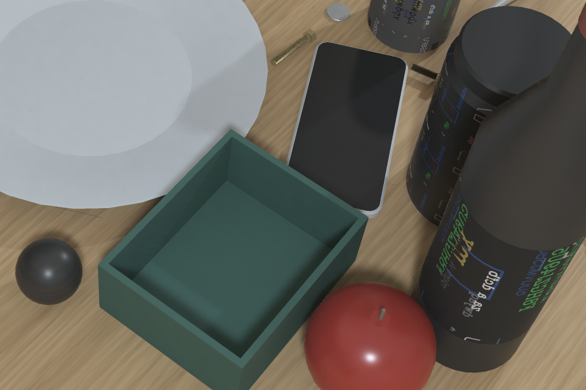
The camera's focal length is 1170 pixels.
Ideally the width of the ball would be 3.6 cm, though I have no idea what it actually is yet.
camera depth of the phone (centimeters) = 84.7
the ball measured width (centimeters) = 4.2
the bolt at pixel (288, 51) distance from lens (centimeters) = 88.5
